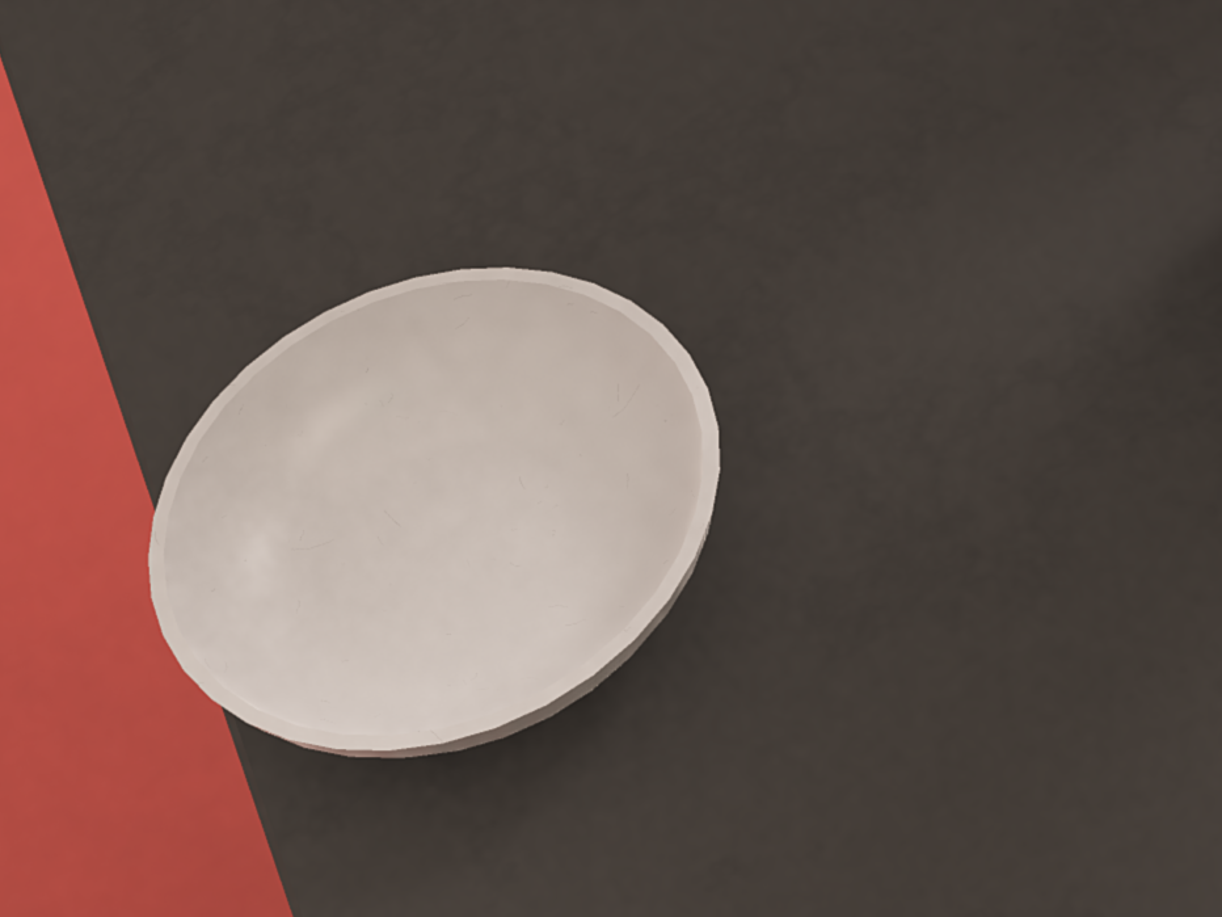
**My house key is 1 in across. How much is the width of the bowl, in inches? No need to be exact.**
4 in

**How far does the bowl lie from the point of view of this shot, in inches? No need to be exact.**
20 in

